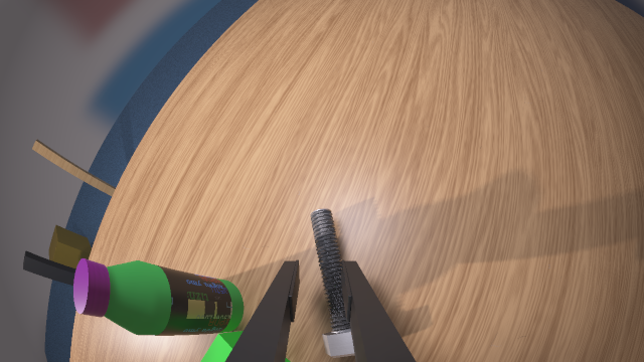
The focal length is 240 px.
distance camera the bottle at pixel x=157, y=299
About 10.1 cm.
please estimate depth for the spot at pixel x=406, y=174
About 17.6 cm.
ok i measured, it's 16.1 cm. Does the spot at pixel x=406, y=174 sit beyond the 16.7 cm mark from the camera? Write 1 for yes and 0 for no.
0
